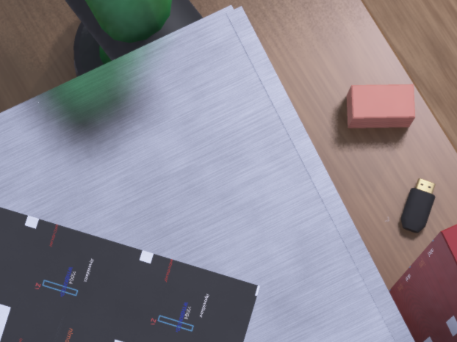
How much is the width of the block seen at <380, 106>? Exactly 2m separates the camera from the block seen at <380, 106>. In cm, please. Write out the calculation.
Depth ≈ 200.0 cm (as stated)
Endpoints: (380, 84), (381, 127)
Size in the image = sqrt((381 - 380)^2 + (127 - 84)^2) = 43 px
Focal length ≈ 2270 px
True size = depth * size in the image / focal length = 200.0 * 43 / 2270 = 3.8 cm
